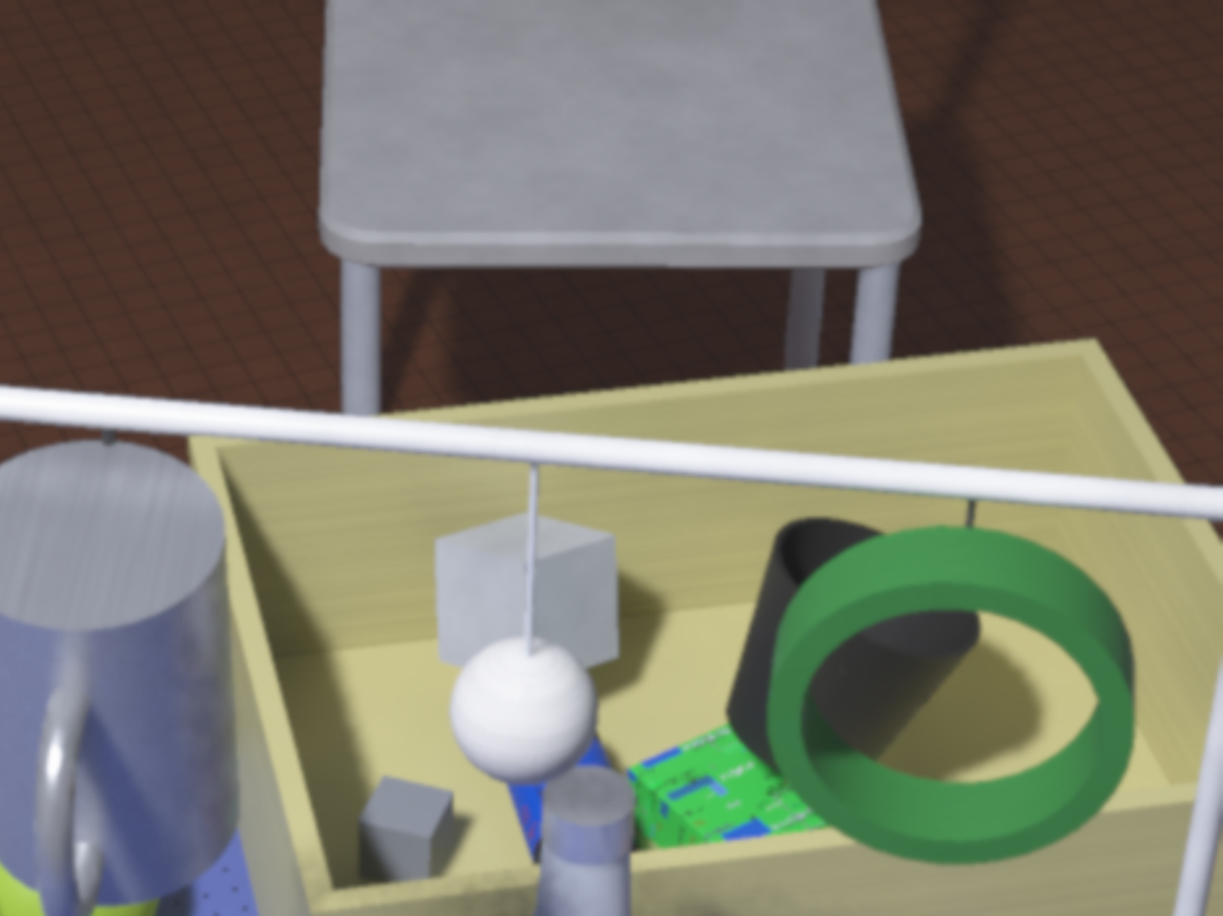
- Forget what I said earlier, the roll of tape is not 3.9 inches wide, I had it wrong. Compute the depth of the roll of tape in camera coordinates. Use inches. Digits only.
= 37.7
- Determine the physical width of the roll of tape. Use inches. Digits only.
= 3.6
